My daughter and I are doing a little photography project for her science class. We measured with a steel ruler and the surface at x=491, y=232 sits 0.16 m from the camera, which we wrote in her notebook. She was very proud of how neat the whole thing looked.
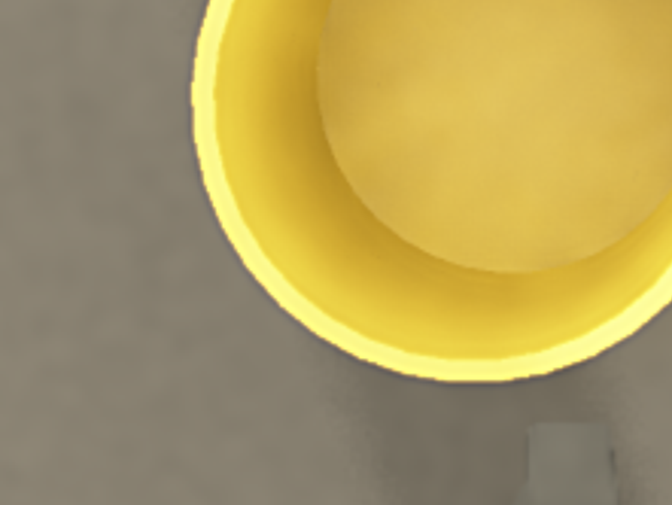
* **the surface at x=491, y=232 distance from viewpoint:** 0.16 m
